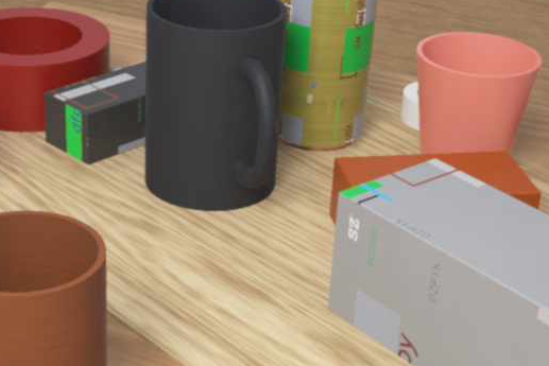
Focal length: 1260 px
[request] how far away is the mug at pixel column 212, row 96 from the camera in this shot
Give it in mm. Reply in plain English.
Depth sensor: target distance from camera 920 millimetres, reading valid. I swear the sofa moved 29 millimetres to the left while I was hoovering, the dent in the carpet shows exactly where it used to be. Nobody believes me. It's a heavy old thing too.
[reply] 920 millimetres, as you mentioned.
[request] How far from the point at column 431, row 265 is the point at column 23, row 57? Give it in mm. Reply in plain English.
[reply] 455 millimetres
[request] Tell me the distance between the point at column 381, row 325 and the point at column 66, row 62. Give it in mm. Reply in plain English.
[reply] It comes to 396 millimetres.
